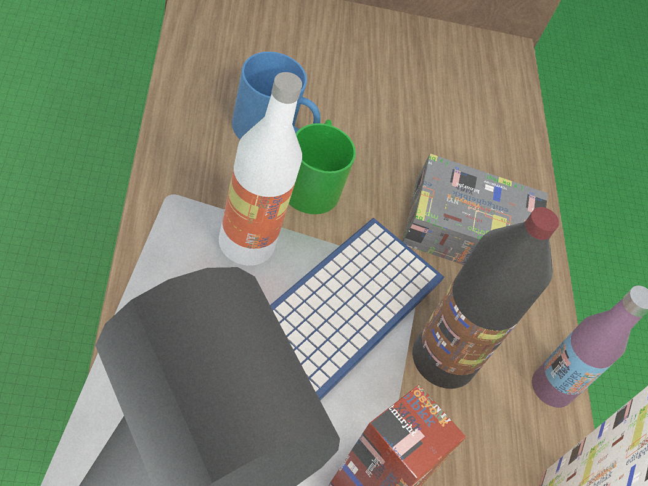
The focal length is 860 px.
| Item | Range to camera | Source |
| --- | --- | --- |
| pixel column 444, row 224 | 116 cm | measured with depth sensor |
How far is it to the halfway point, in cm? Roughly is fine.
58
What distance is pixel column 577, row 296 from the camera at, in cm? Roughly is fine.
208
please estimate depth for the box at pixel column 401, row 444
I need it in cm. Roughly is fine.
83
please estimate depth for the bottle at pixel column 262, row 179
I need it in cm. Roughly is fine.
98
